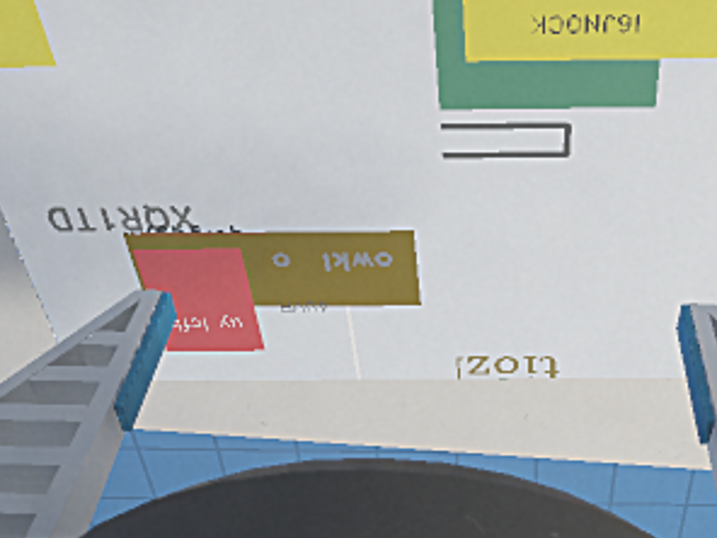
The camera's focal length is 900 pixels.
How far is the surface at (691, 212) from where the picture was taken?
Close to 19.9 cm.
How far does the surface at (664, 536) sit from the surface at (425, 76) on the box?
About 25.9 cm, straight-line.
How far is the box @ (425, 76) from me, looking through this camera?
That's 18.7 cm.
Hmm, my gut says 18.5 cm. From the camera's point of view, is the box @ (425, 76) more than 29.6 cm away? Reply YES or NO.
NO.
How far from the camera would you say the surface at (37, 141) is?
Somewhere near 21.2 cm.
